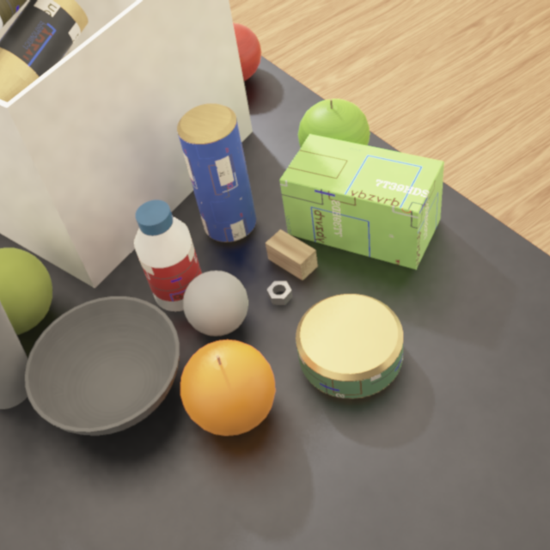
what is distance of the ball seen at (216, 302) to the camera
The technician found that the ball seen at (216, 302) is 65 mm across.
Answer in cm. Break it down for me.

Physical size = 6.5 cm, as given
Edge pixels: (192, 280), (238, 326)
Size in pixels = √((238 − 192)² + (326 − 280)²) = 65 px
Focal length ≈ 740 px
Distance = focal length × physical size ÷ size in pixels = 740 × 6.5 ÷ 65 = 74.0 cm
